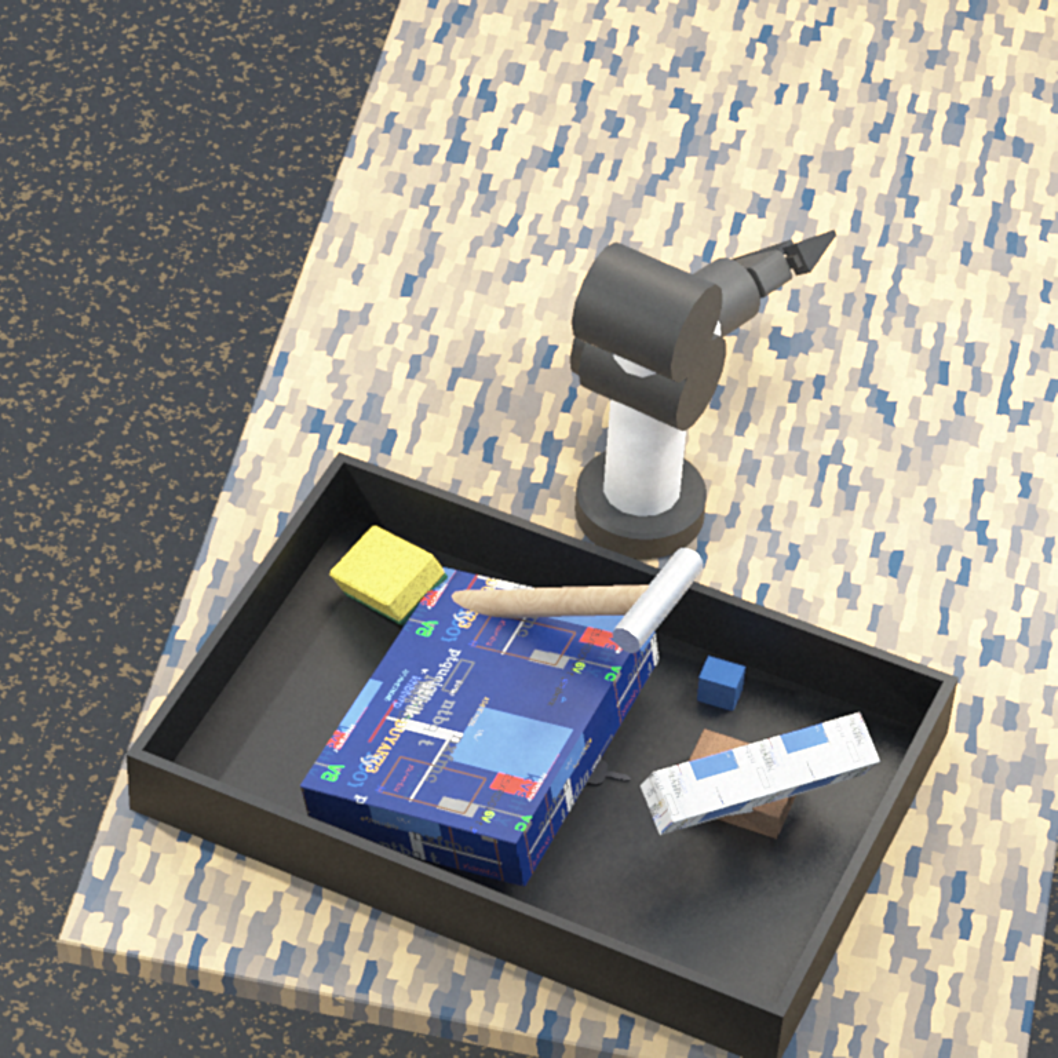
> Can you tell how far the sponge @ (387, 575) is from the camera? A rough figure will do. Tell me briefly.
Its depth is about 332 cm.
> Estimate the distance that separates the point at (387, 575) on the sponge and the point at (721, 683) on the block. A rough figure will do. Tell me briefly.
Around 31 cm, point to point.
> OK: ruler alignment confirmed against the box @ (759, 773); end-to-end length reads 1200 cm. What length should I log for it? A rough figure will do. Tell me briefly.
About 20 cm, going by the photo. Is 1200 cm a typo?
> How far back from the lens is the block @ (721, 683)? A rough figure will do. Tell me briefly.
Maybe 328 cm.
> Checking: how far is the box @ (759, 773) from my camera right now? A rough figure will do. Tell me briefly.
Maybe 313 cm.
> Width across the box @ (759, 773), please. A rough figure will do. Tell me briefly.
Close to 5 cm.
